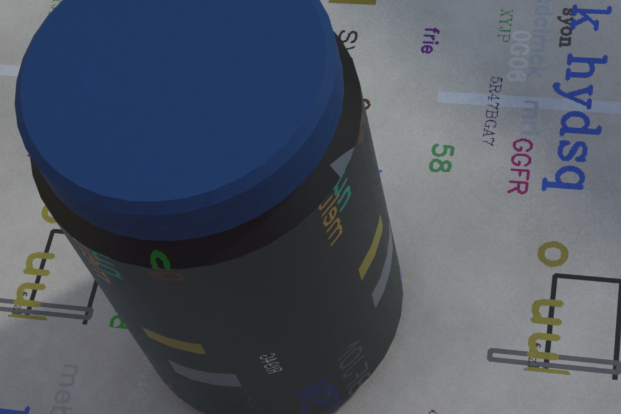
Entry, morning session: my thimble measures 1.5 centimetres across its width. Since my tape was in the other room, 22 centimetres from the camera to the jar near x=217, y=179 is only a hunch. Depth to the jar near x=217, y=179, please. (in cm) 26.3
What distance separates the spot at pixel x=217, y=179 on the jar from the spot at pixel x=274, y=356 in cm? 7.2
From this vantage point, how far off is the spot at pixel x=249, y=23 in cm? 28.2
